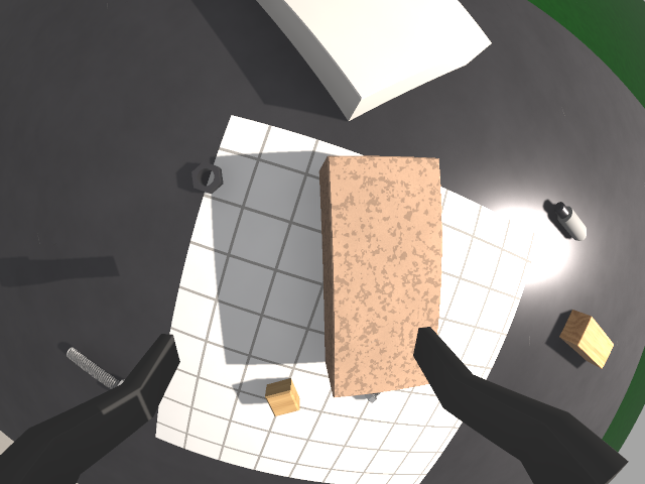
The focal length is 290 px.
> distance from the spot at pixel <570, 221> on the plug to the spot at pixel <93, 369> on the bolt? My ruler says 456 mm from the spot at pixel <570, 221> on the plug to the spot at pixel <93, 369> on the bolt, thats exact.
456 mm
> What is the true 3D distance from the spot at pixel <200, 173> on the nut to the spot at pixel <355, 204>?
About 110 mm
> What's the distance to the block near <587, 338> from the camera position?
About 211 mm
